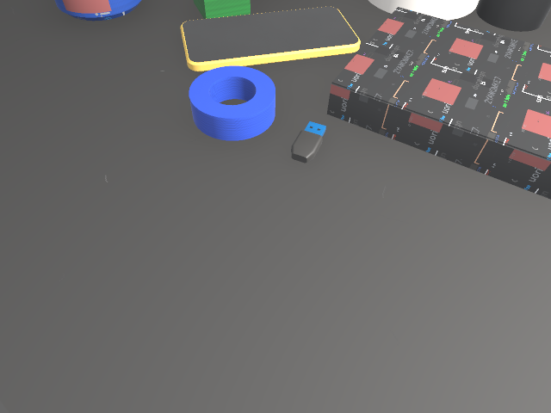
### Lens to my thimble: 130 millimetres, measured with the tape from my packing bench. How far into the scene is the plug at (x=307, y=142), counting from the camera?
Maybe 256 millimetres.

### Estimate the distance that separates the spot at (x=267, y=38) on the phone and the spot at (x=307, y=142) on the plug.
Just about 128 millimetres.

